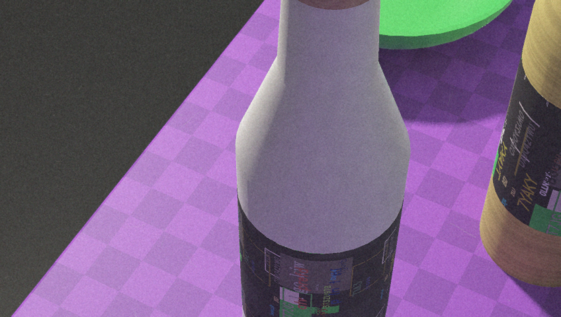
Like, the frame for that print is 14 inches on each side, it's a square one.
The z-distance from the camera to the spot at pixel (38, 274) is 64 inches.
